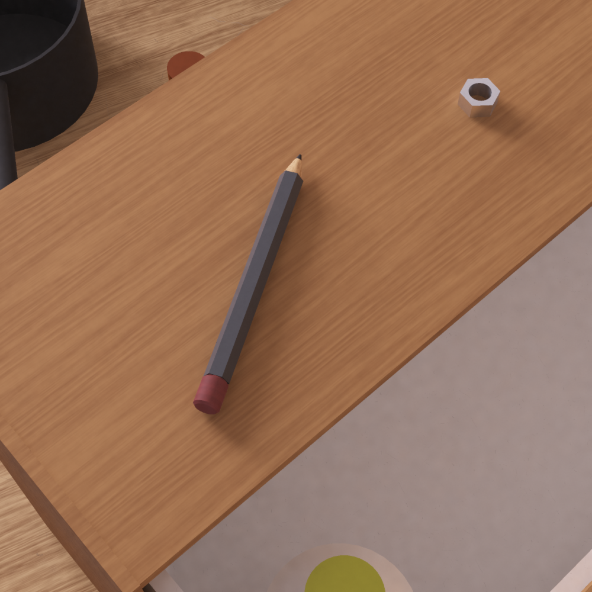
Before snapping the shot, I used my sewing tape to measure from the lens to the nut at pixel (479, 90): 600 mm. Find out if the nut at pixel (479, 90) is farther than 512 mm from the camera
Yes
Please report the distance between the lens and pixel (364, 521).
About 688 mm
